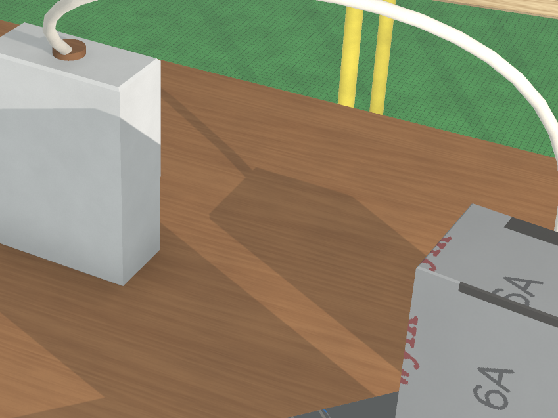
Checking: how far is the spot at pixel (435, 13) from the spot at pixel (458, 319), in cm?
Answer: 250 cm
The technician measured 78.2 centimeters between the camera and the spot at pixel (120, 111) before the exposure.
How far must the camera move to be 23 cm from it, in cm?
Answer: 55.2 cm
